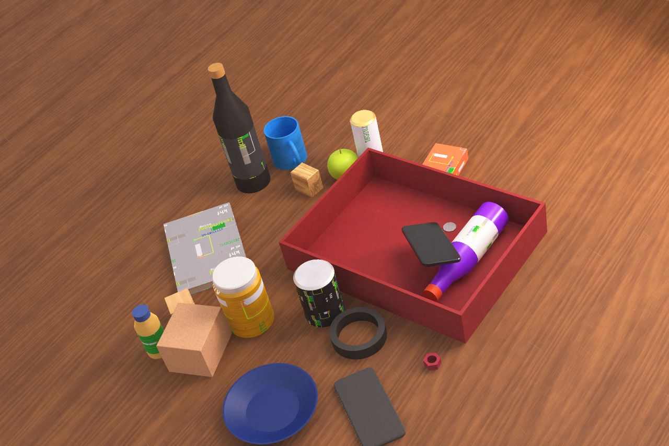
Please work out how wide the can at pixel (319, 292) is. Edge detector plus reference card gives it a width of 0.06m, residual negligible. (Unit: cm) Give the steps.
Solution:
Real size ≈ 6.0 cm (given)
Answer: 6.0 cm
